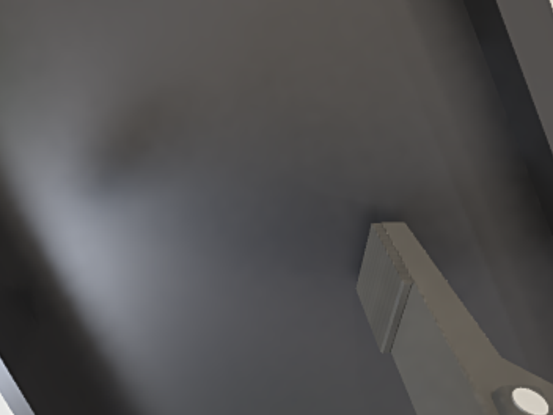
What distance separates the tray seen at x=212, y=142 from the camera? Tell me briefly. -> About 4.9 inches.
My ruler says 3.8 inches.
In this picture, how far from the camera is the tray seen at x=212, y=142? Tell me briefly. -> Depth: 3.8 inches.
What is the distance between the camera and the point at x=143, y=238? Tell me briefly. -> The depth is 4.1 inches.
